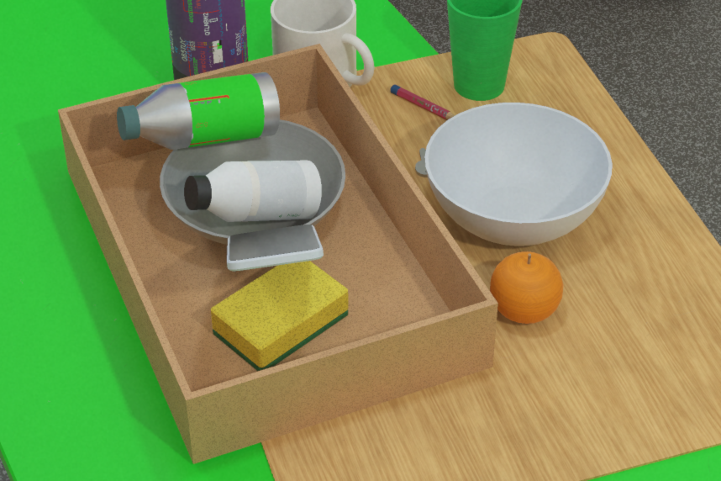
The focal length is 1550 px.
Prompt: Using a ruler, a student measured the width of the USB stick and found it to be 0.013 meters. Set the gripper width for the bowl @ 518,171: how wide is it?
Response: Approximately 0.16 meters.

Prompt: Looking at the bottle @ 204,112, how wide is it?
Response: Approximately 0.06 meters.

